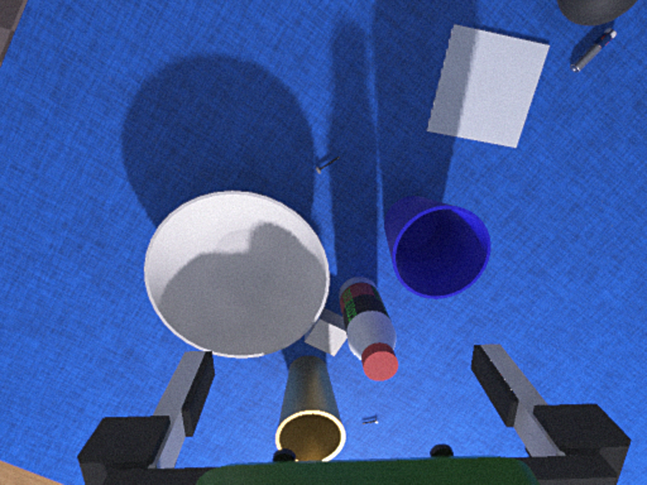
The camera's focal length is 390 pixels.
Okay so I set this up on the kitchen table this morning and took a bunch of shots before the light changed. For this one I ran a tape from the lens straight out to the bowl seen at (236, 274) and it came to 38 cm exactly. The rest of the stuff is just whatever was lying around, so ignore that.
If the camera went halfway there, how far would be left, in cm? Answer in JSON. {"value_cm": 19}
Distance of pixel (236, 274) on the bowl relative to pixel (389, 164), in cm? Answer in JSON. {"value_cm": 18.1}
